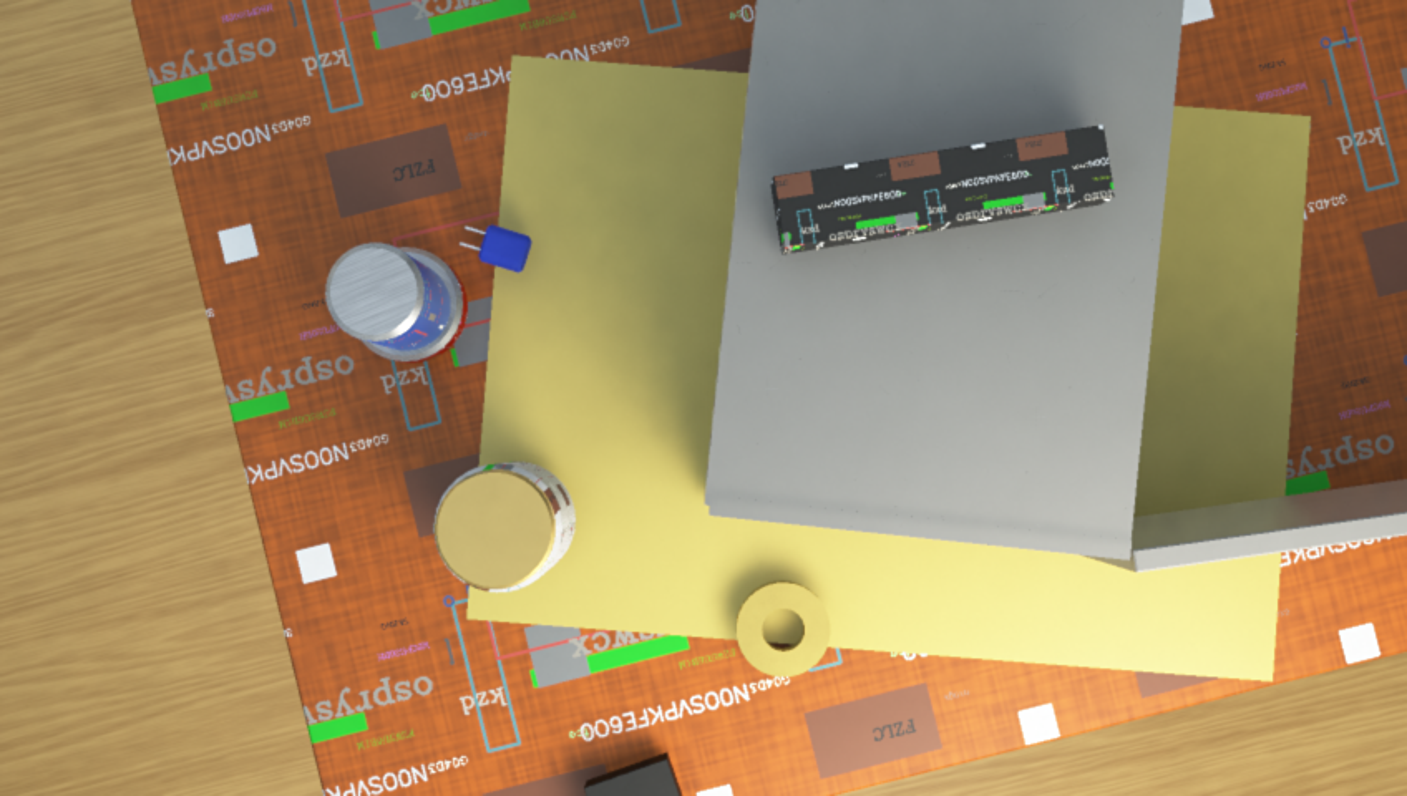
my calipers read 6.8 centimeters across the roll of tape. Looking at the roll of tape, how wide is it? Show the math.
Physical span = 6.8 cm (your figure)
Answer: 6.8 cm
